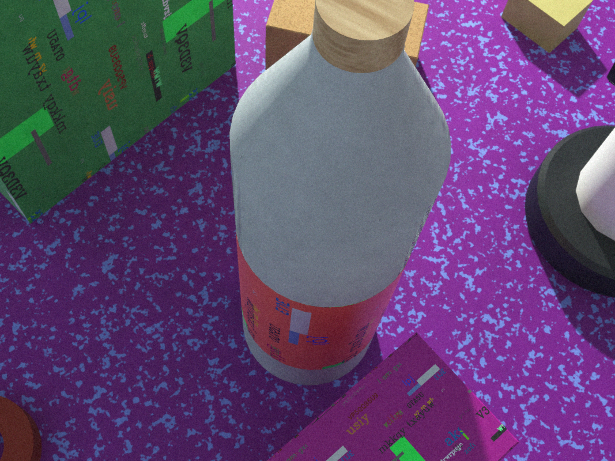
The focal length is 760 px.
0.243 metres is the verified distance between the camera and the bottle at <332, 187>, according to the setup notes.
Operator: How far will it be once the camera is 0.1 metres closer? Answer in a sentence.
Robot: Going by the figure you gave, it's 0.143 metres.
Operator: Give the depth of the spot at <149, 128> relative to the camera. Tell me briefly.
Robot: Depth: 0.509 metres.
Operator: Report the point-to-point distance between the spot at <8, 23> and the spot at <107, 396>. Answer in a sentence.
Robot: I get 0.213 metres.
